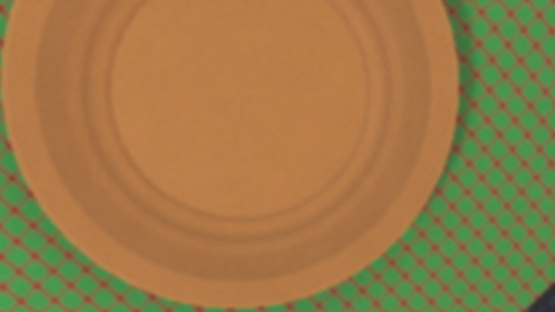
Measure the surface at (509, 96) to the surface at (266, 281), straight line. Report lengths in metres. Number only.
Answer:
0.18
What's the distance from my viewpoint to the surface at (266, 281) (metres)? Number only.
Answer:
0.398
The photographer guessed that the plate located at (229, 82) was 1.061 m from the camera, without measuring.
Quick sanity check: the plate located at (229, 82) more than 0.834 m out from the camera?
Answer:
no
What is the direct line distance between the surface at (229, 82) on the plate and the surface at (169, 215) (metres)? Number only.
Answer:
0.081
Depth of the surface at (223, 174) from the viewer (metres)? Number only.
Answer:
0.395
